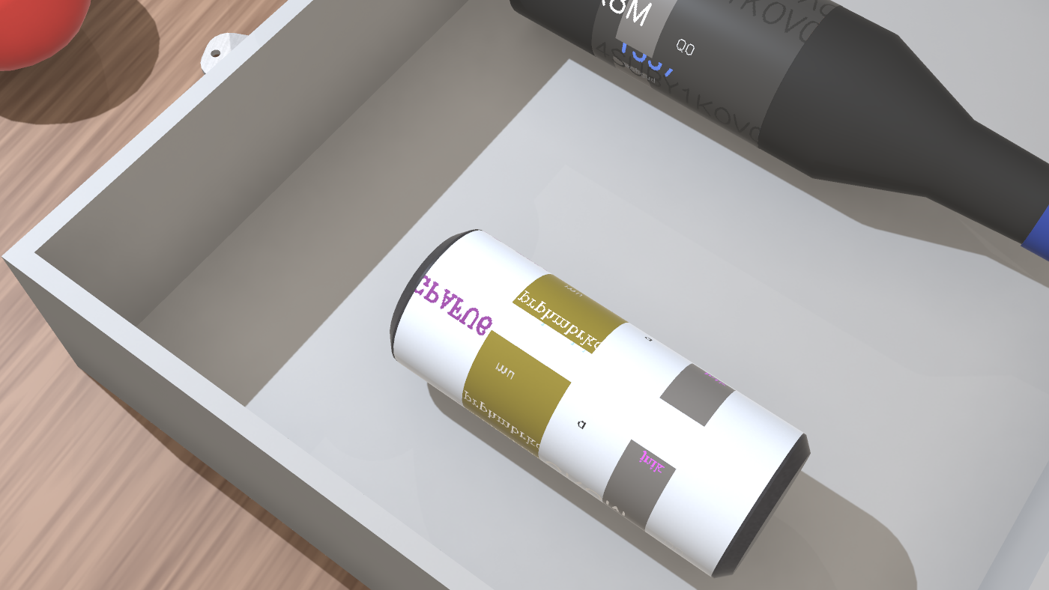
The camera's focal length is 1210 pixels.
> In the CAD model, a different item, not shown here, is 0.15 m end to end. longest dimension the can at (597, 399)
0.133 m
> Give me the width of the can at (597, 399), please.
0.051 m
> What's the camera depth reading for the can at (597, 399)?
0.366 m
